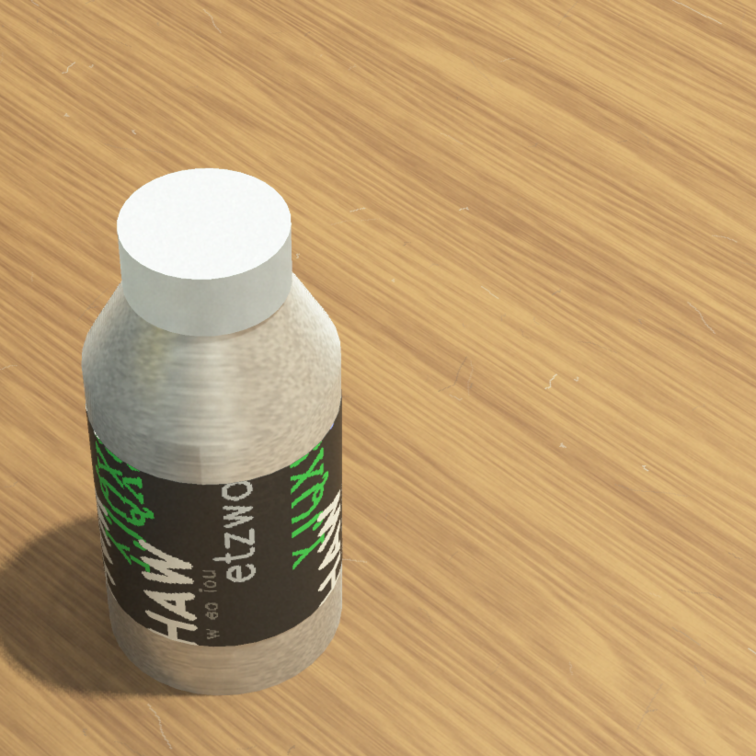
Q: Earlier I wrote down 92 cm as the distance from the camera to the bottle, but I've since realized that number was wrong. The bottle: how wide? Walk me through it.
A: Distance from the camera ≈ 41.8 cm
Edge pixels: (89, 434), (342, 429)
Apparent size = √((342 − 89)² + (434 − 429)²) = 253 px
Focal length ≈ 2290 px
True size = distance from the camera × apparent size / focal length = 41.8 × 253 / 2290 = 4.6 cm
